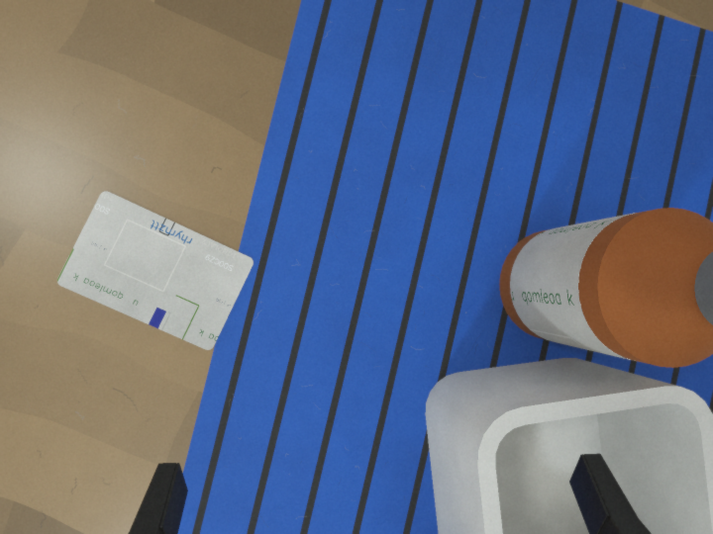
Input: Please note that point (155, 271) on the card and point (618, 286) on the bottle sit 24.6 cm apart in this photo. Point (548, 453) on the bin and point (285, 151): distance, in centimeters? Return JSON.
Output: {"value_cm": 25.2}
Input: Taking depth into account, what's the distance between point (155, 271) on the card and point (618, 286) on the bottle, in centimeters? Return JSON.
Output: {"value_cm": 24.6}
